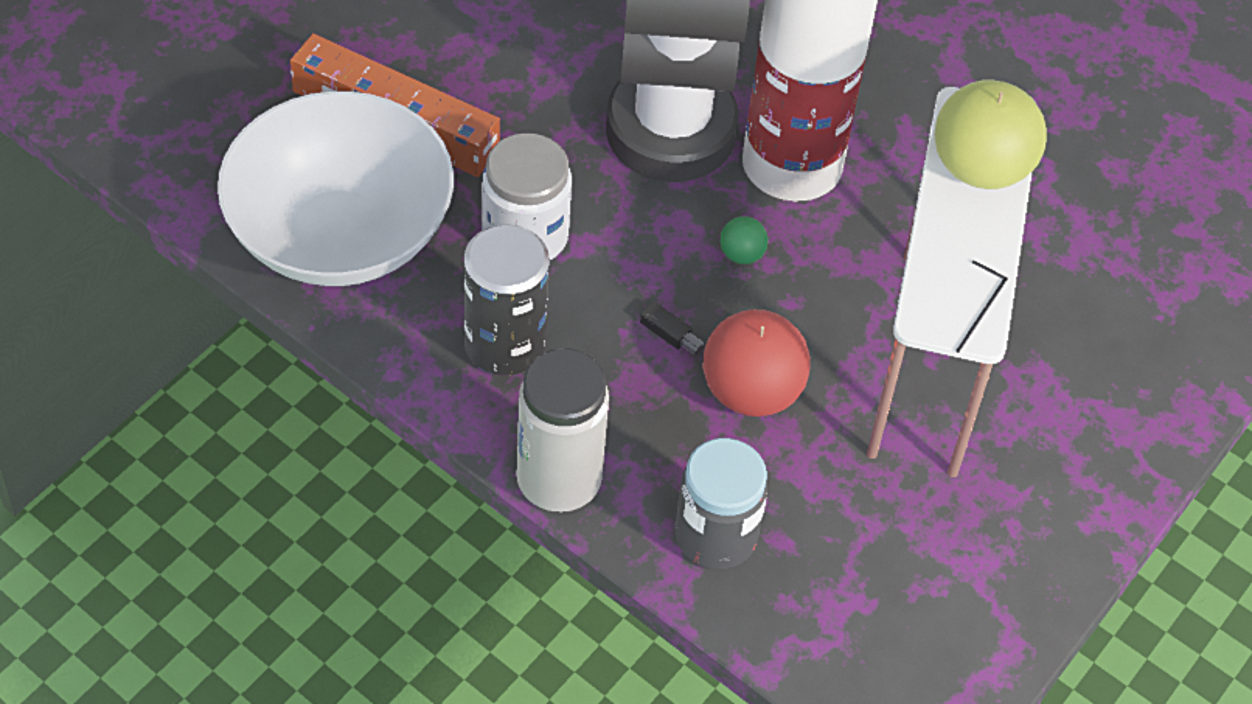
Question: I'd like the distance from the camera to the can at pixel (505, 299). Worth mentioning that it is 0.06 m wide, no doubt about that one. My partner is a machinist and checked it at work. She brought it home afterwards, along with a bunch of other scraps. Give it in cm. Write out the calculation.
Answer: Physical size = 6.0 cm, as given
Edges: (465, 299), (547, 299)
Size in the image = 547 - 465 = 82 px
Focal length ≈ 2250 px
Distance = focal length · physical size / size in the image = 2250 · 6.0 / 82 = 164.6 cm
